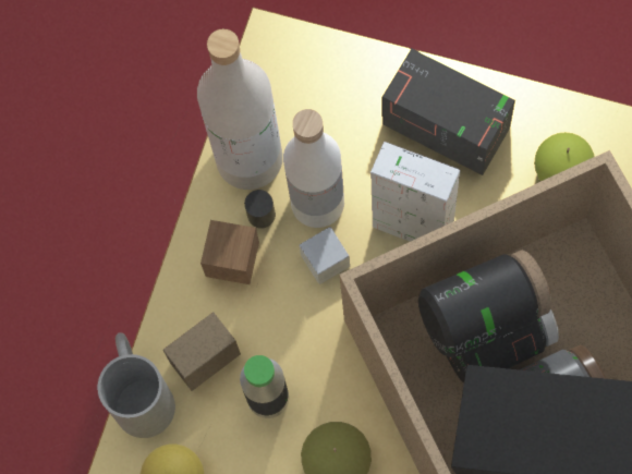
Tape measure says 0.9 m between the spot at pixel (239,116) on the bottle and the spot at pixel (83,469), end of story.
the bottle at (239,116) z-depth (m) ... 1.61
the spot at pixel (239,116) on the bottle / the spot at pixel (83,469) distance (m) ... 0.9
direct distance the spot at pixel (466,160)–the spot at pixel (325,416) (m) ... 0.33
